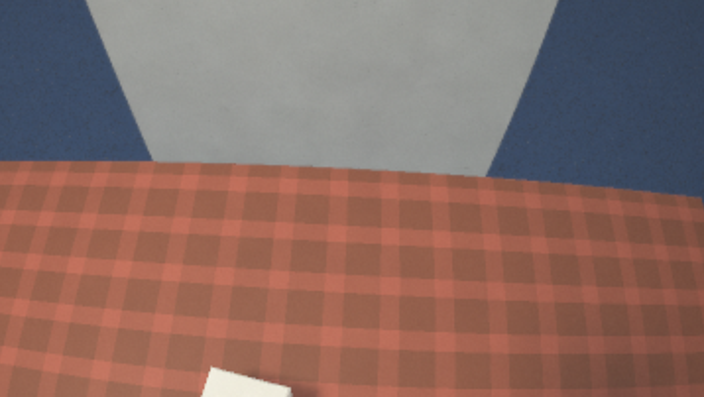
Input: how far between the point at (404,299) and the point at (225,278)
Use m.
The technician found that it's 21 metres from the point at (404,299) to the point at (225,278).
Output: I think there's been a mix-up: it looks like 0.095 metres, not 21 metres.
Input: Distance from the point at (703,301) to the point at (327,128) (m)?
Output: About 0.636 metres.
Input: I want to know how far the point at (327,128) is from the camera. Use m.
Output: About 0.845 metres.
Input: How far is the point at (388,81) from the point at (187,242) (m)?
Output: About 0.521 metres.
